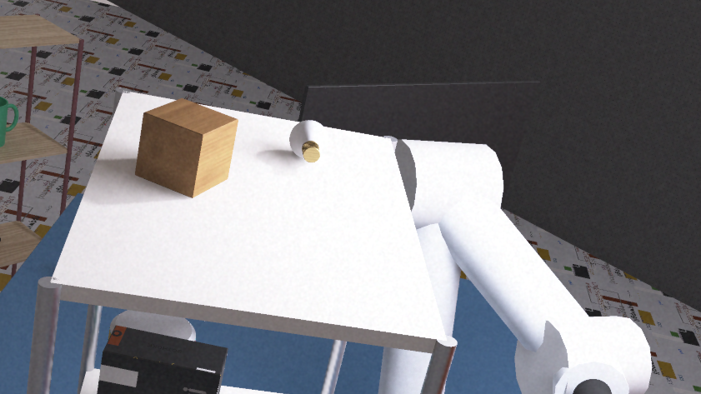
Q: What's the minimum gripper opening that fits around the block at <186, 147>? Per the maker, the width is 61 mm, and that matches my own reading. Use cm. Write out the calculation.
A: True span ≈ 6.1 cm (as stated)
No estimate is needed, so the answer is 6.1 cm.
